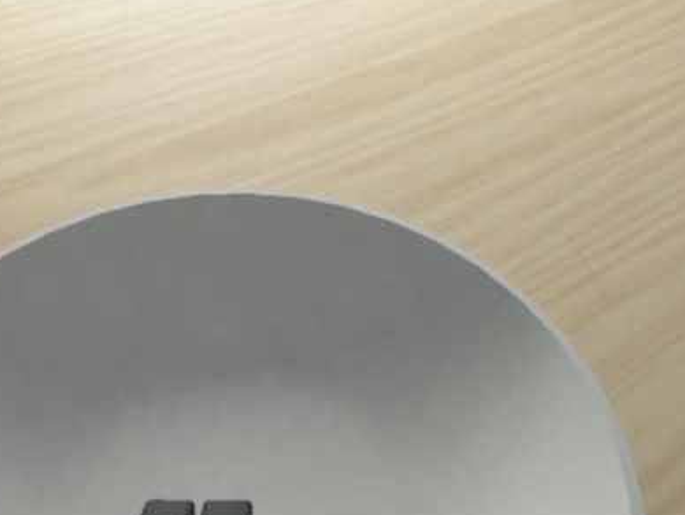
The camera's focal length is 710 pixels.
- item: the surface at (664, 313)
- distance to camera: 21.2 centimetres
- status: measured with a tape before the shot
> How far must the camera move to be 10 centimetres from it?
11.2 centimetres
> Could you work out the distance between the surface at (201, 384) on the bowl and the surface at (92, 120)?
13.6 centimetres
